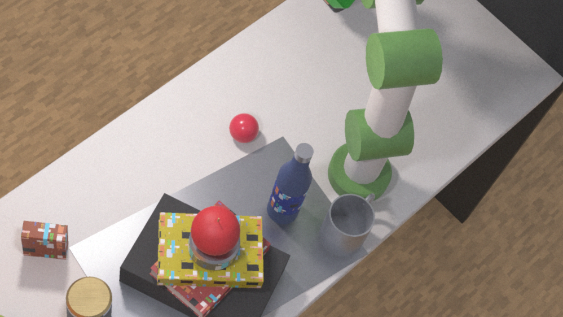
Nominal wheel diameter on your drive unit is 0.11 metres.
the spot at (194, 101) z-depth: 2.03 metres
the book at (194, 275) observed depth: 1.72 metres
